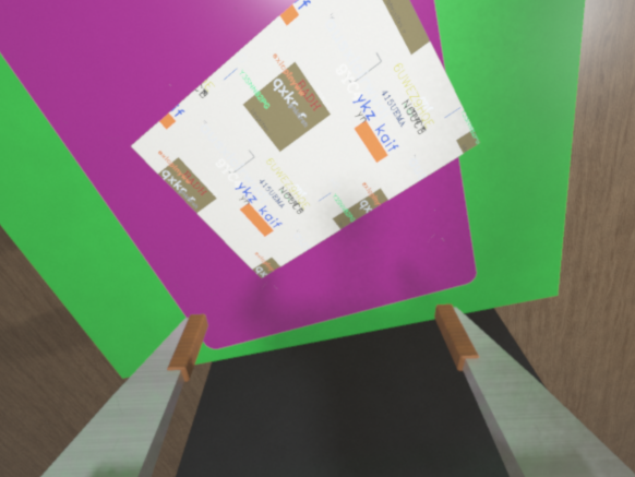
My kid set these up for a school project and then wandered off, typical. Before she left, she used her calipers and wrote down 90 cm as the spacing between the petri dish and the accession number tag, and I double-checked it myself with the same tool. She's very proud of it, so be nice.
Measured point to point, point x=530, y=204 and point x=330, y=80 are 27 cm apart.
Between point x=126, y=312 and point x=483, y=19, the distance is 53 cm.
